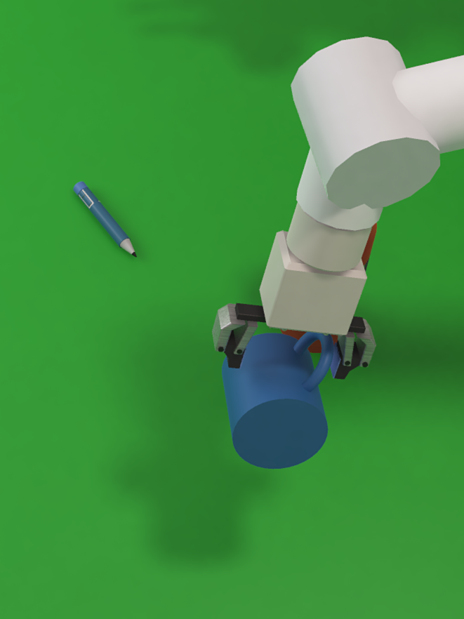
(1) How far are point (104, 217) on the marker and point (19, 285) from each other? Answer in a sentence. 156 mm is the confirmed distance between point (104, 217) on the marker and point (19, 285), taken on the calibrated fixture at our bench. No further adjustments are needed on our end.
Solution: You said it's 156 mm.
